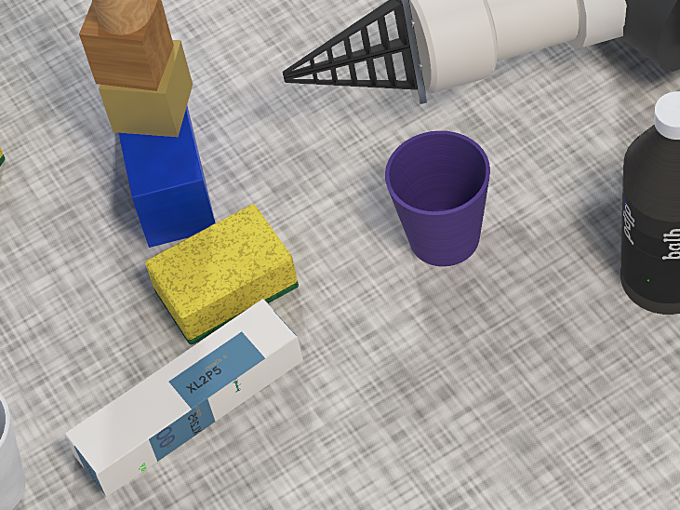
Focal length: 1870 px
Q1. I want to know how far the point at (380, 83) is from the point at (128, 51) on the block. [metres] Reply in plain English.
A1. Around 0.19 m.

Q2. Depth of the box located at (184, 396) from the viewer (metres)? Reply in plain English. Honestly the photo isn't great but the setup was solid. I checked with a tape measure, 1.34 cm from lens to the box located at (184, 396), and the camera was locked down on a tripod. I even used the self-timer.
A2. I think there's been a mix-up: it looks like 1.34 m, not 1.34 cm.

